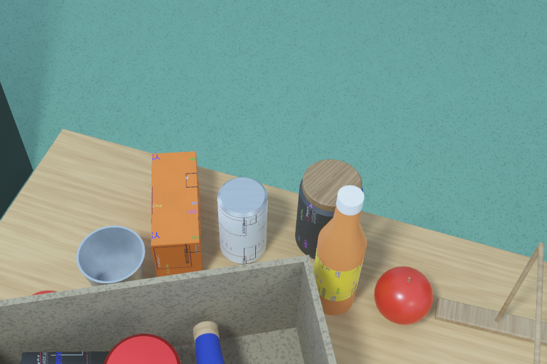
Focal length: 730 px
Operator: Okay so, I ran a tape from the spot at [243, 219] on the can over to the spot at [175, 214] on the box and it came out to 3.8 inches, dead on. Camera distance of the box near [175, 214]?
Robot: The camera is 38.5 inches from the box near [175, 214].
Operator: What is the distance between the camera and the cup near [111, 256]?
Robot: Depth: 39.7 inches.
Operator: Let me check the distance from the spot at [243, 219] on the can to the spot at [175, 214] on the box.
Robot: Straight line: 3.8 inches.
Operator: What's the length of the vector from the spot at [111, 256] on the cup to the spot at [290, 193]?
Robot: It comes to 11.1 inches.
